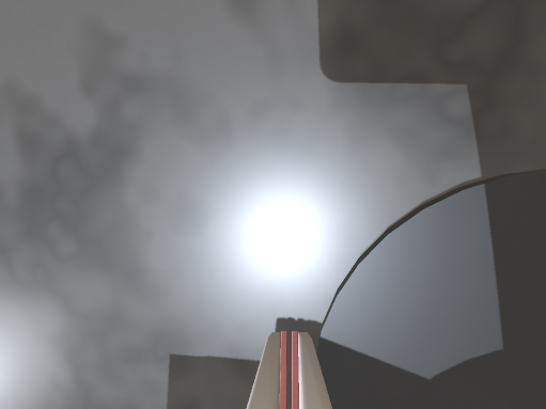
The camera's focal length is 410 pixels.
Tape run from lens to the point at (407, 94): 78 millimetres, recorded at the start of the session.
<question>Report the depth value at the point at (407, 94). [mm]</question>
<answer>78 millimetres.</answer>
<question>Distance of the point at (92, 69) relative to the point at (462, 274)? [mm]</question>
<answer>85 millimetres.</answer>
